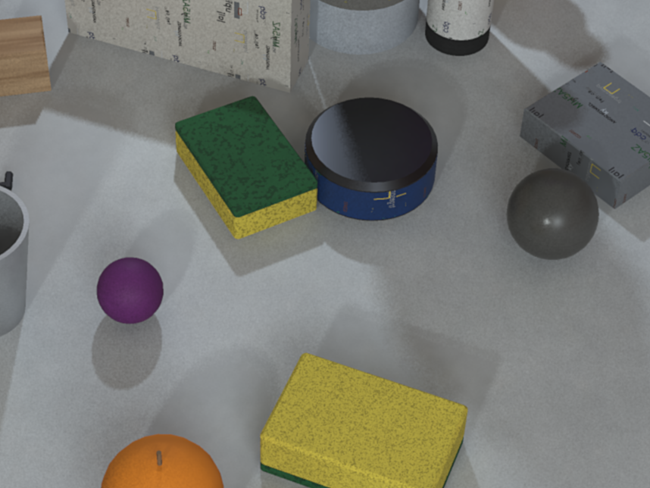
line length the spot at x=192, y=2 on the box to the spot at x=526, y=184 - 0.261m
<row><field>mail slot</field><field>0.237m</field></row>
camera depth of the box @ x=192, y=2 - 1.108m
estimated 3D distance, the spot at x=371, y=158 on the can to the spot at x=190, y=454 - 0.261m
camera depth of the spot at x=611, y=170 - 1.059m
